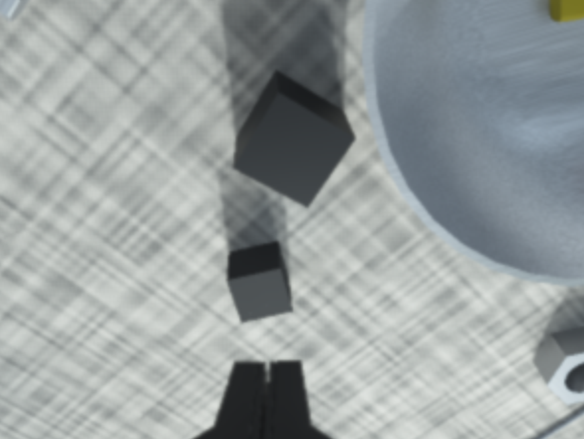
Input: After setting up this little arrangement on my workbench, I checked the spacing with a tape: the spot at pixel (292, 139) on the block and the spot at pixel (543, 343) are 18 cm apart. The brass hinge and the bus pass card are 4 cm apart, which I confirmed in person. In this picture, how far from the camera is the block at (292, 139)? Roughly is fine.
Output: Around 19 cm
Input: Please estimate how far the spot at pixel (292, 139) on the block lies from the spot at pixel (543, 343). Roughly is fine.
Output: 18 cm
